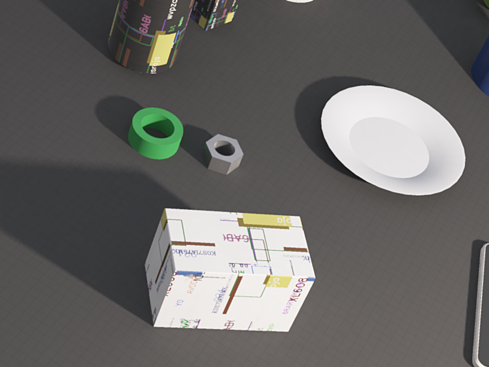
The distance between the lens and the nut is 120.6 centimetres.
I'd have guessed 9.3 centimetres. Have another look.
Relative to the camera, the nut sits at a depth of 120.6 centimetres.
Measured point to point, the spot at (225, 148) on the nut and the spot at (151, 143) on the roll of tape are 7.8 centimetres apart.
